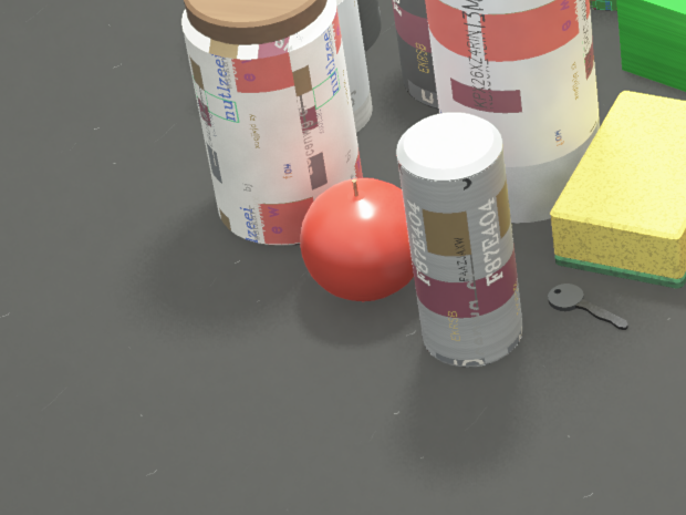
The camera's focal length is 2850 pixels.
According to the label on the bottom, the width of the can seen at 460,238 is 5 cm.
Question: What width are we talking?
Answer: 5 cm

